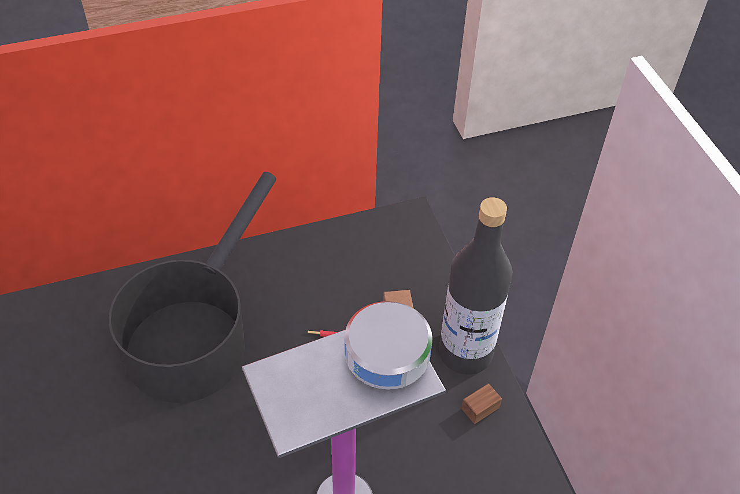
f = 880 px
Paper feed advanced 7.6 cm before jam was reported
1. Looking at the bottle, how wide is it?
7.3 cm
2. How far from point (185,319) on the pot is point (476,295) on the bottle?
43.5 cm
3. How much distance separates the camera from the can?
84 cm
